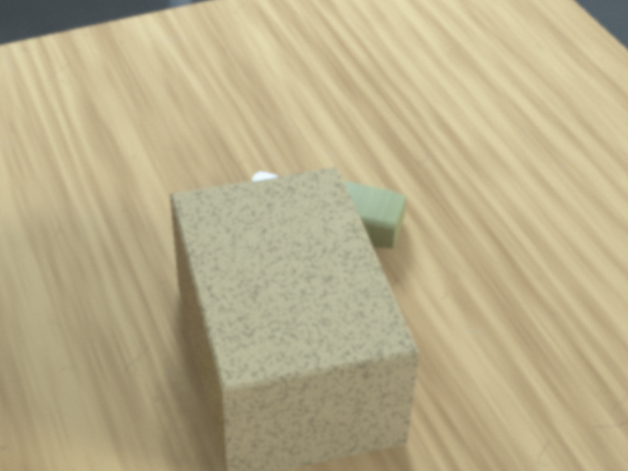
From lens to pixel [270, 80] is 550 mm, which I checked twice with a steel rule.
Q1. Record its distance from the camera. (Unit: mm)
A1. 550 mm

